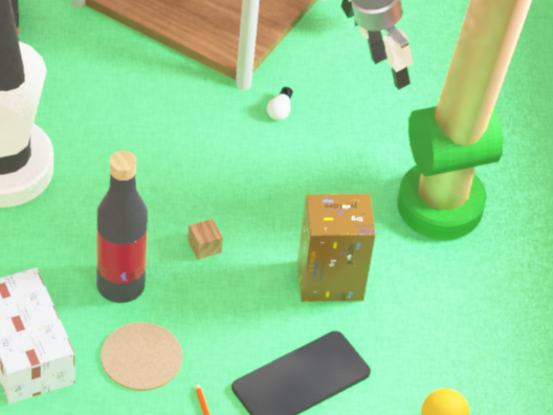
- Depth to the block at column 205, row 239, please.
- 7.9 feet
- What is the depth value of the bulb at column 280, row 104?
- 8.4 feet
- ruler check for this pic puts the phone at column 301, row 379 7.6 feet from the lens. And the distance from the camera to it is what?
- 7.6 feet
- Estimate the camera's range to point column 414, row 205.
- 8.1 feet
